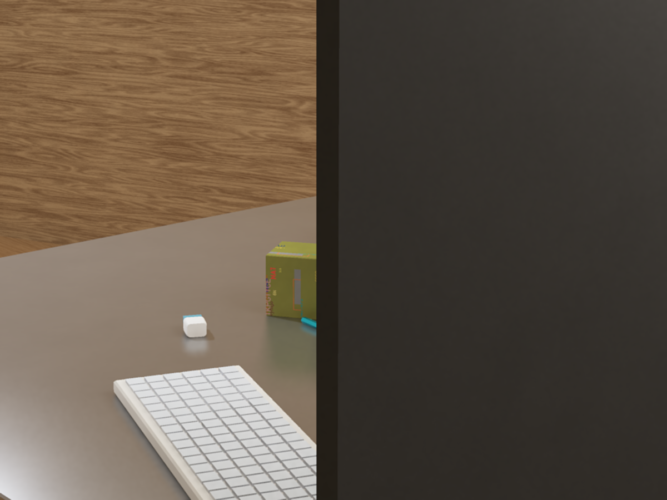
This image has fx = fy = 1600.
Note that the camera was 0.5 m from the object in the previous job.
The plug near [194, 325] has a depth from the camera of 1.7 m.
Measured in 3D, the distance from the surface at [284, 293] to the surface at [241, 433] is 0.4 m.
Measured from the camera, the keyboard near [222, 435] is 1.4 m away.
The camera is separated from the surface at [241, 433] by 1.4 m.
